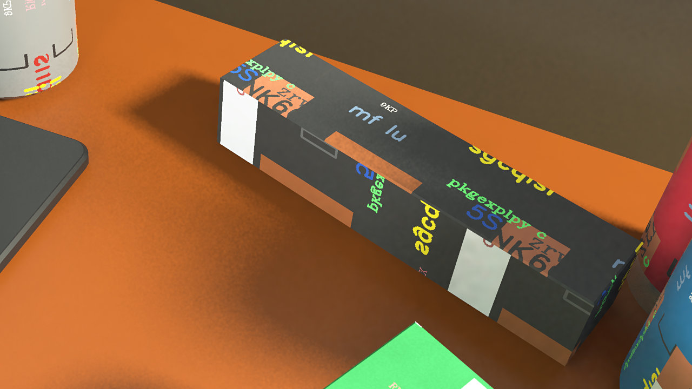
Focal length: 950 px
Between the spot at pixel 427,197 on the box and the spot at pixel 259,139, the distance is 91 mm.
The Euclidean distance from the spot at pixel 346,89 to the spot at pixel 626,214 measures 151 mm.
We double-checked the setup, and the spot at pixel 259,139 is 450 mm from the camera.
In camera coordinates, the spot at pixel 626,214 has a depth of 475 mm.
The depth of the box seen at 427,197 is 403 mm.
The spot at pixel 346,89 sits 450 mm from the camera.
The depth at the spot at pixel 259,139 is 450 mm.
